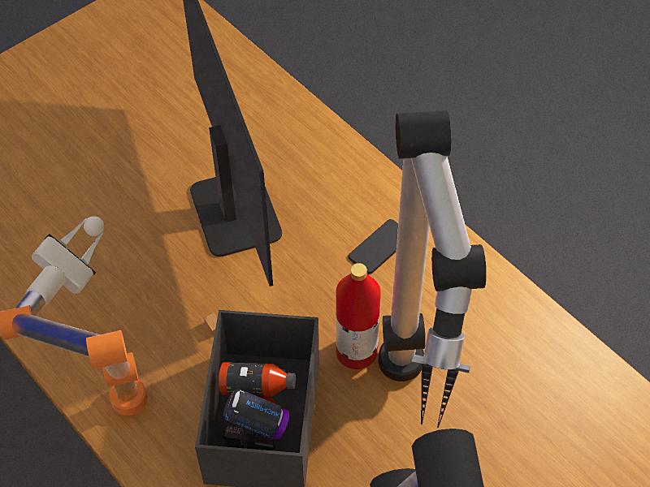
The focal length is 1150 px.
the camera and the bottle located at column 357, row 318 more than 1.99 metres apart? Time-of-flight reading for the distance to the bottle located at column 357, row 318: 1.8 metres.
no
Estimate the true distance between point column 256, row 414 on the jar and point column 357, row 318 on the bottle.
0.22 metres
